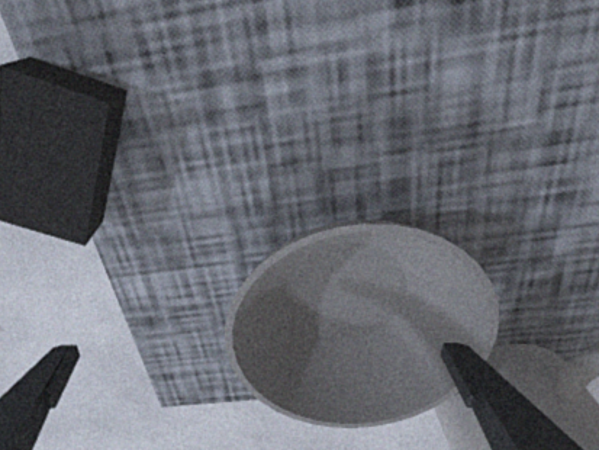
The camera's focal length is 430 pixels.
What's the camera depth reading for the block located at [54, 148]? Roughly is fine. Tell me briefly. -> 6 in or so.
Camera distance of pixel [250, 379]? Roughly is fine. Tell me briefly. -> I'd estimate 7 in.
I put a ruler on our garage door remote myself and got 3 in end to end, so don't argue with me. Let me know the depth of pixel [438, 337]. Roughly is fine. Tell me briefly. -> It's roughly 8 in from the lens.
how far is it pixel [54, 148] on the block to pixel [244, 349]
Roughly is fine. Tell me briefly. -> Roughly 4 in in a straight line.
